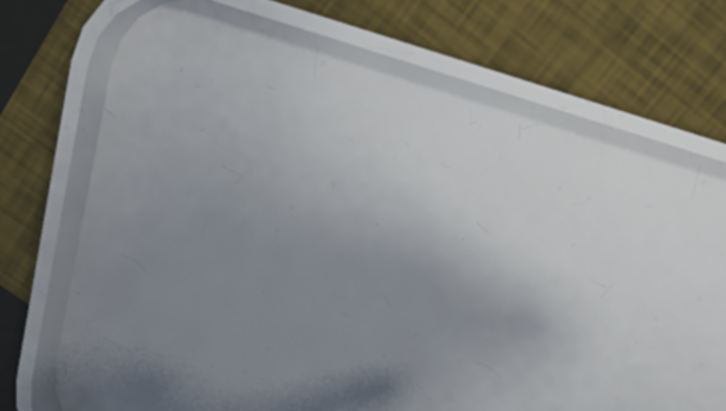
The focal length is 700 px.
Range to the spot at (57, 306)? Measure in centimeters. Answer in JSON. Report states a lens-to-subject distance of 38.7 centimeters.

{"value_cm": 38.7}

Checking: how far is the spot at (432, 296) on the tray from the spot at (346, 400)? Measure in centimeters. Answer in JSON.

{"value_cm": 7.7}

